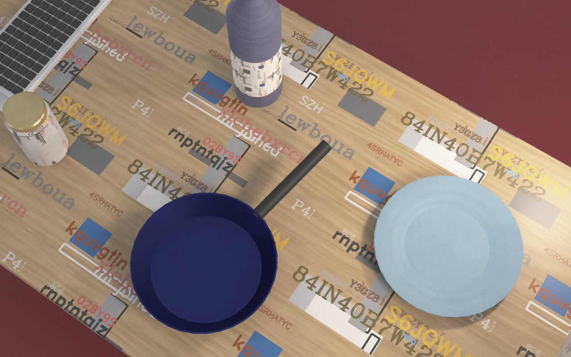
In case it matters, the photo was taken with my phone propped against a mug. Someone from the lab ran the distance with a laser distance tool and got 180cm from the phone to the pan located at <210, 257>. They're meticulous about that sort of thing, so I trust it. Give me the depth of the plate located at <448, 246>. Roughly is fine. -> 181cm.
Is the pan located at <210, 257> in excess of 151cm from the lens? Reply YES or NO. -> YES.
